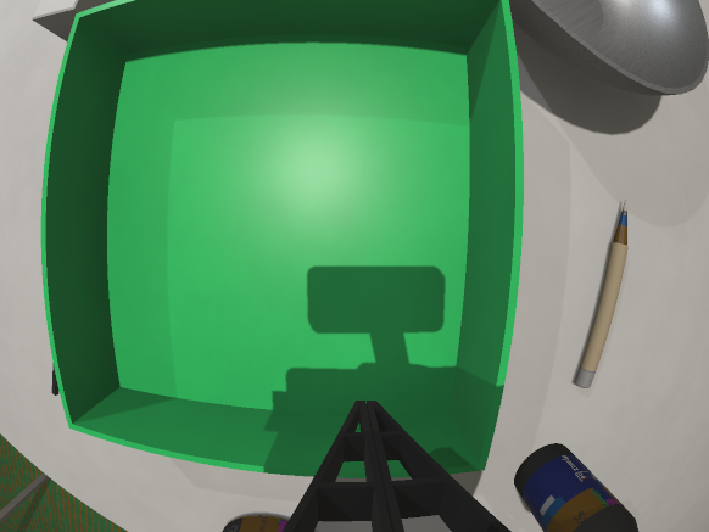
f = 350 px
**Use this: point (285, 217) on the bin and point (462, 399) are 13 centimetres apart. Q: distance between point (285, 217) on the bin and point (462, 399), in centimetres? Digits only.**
13

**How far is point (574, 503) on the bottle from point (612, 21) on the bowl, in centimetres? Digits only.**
31.5

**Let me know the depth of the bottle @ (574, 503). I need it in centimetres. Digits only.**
13.9

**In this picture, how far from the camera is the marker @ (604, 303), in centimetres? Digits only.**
17.7

